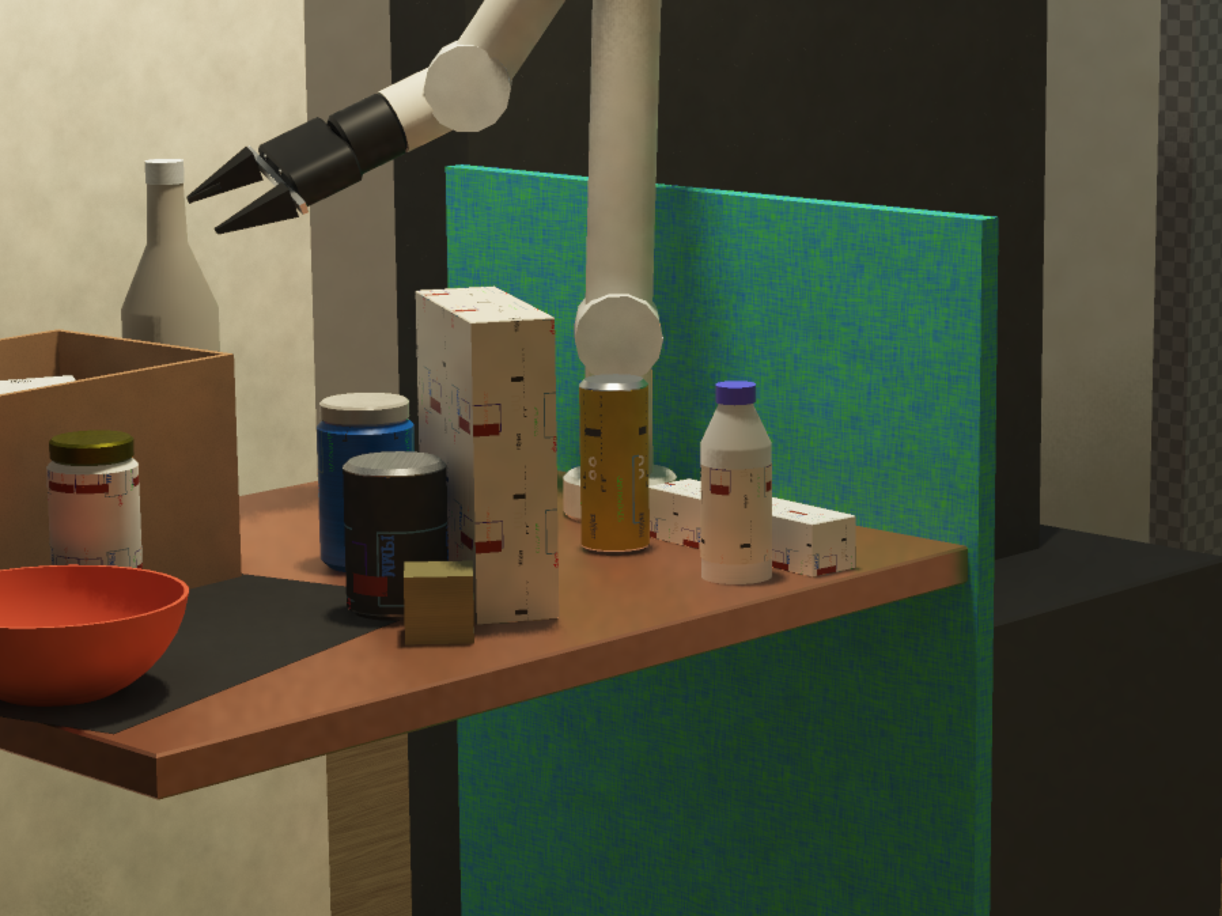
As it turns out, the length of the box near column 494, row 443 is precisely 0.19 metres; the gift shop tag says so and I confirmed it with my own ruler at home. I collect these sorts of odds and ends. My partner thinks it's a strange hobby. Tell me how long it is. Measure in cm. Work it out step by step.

True span = 19.0 cm (given)
Answer: 19.0 cm
